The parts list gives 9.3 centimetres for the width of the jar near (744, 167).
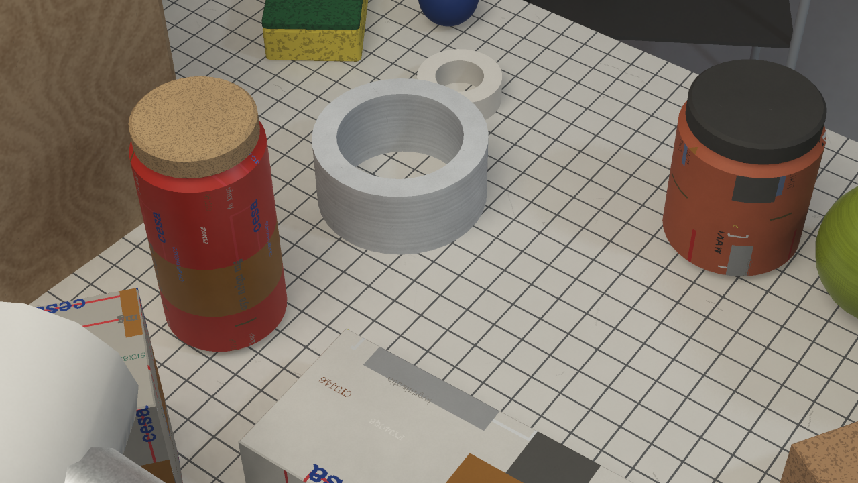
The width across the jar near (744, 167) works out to 9.3 centimetres.
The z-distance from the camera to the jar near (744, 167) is 87.8 centimetres.
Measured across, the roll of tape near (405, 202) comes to 11.9 centimetres.
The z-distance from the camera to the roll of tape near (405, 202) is 93.4 centimetres.
